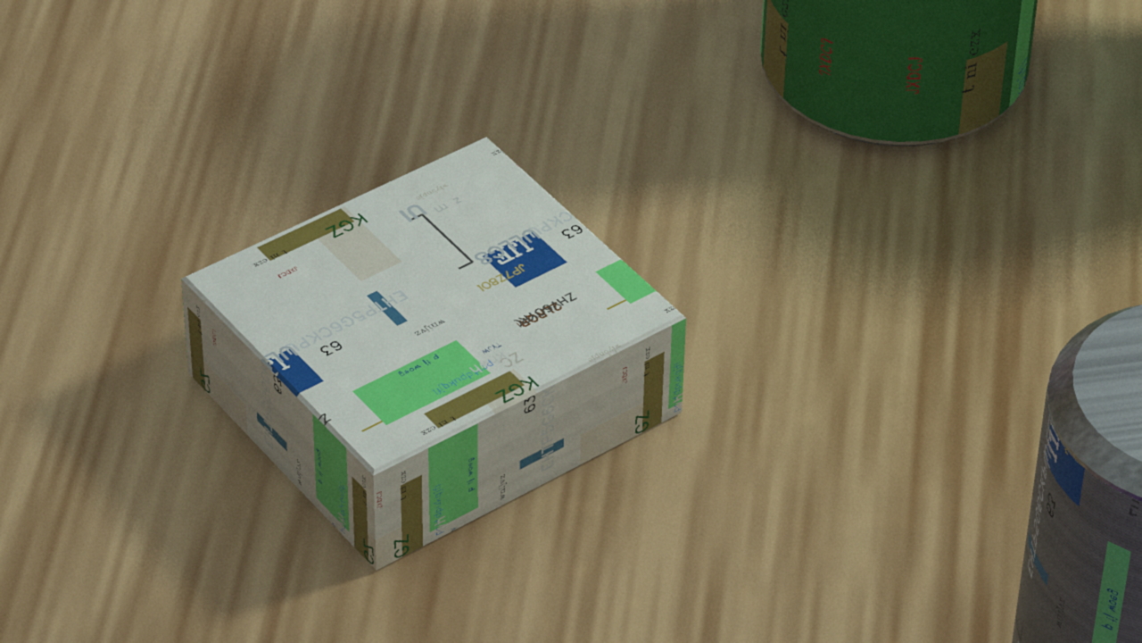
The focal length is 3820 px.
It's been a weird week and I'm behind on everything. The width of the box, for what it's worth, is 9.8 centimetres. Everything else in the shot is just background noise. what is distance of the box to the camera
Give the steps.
Physical size: about 9.8 cm, as given
Edges: (251, 438), (612, 251)
Size in pixels = sqrt((612 - 251)^2 + (438 - 251)^2) = 407 px
Distance from the camera = focal length * physical size / size in pixels = 3820 * 9.8 / 407 = 92.0 cm
